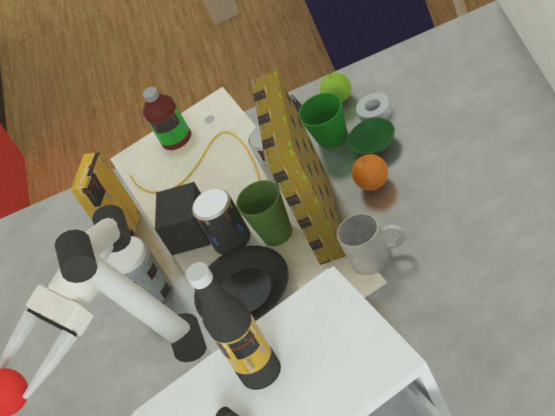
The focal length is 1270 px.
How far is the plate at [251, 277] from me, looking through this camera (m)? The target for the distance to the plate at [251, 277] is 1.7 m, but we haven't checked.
The plate at [251, 277] sits 2.26 m from the camera.

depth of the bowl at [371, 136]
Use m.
The camera is separated from the bowl at [371, 136] by 2.38 m.

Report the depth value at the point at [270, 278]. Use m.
The scene depth at the point at [270, 278] is 2.24 m.

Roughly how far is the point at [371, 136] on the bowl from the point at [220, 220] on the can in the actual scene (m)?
Taking depth into account, the point at [371, 136] on the bowl and the point at [220, 220] on the can are 0.35 m apart.

